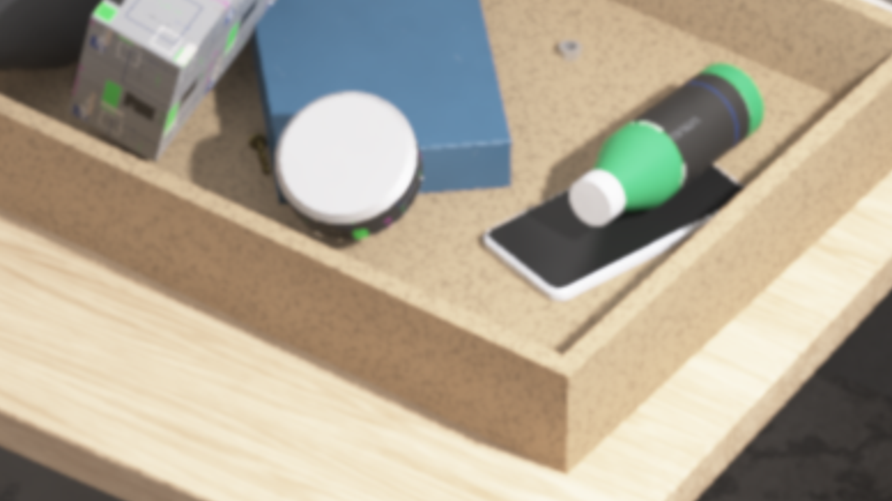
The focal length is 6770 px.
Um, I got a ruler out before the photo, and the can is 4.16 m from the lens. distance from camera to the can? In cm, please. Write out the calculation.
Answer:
Distance = 416.0 cm (given)
No estimate is needed, so the answer is 416.0 cm.
